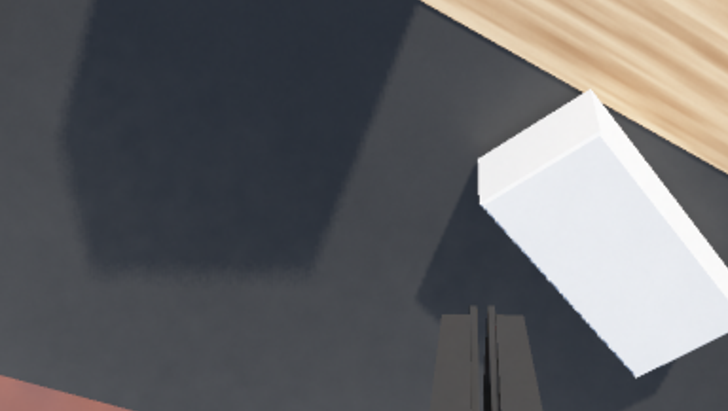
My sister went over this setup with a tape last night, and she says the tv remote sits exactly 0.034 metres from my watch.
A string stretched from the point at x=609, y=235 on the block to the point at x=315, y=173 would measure 0.097 metres.
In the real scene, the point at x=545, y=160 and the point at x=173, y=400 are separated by 0.188 metres, point to point.
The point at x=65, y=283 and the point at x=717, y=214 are 0.229 metres apart.
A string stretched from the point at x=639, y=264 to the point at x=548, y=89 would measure 0.061 metres.
